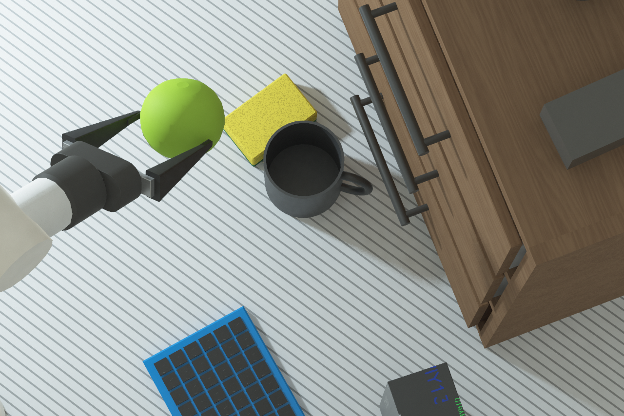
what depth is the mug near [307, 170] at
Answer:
2.18 metres
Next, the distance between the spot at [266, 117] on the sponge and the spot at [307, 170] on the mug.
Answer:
0.08 metres
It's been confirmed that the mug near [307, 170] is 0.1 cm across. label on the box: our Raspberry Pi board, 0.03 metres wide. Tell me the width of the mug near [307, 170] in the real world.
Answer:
About 0.1 metres, going by the photo. Is 0.1 cm a typo?
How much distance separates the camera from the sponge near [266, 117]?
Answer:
2.16 metres
